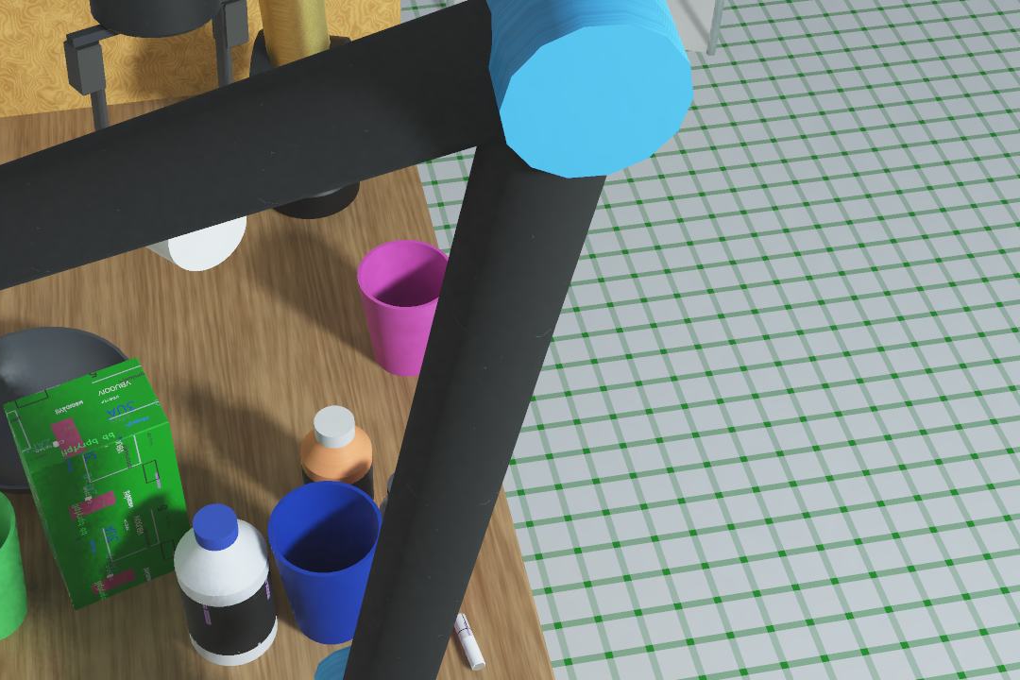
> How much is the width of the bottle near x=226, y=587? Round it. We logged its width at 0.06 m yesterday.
0.06 m
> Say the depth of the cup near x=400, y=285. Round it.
approximately 1.21 m
